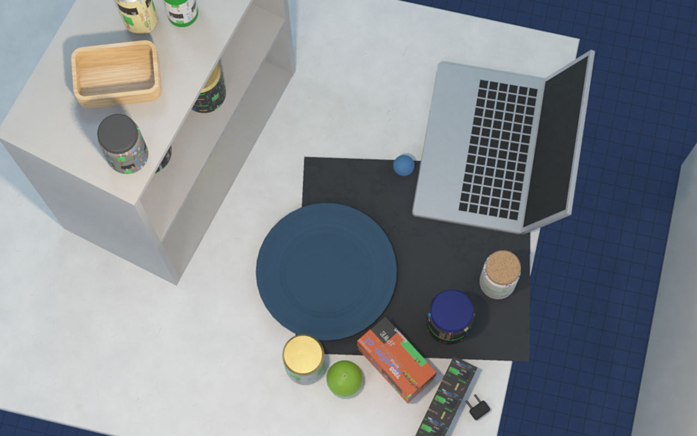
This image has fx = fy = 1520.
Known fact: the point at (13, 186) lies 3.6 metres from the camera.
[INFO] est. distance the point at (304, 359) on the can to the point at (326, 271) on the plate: 0.3 metres
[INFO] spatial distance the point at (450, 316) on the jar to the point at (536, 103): 0.6 metres
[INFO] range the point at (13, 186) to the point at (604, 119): 1.8 metres
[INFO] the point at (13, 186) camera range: 3.6 metres
